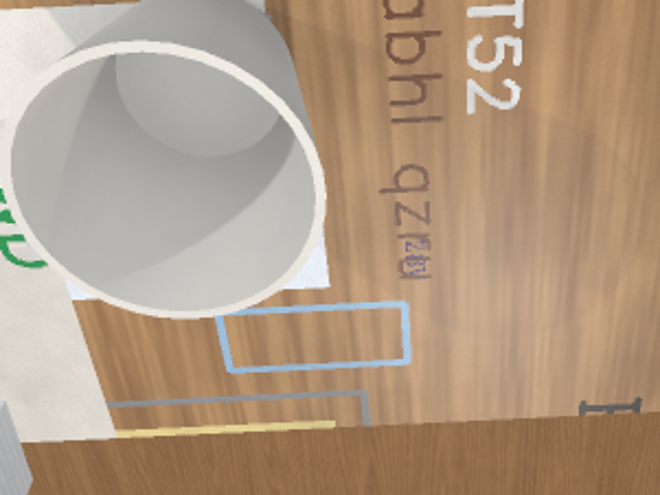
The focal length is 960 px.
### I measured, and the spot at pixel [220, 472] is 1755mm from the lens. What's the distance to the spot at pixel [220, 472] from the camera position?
1755mm.

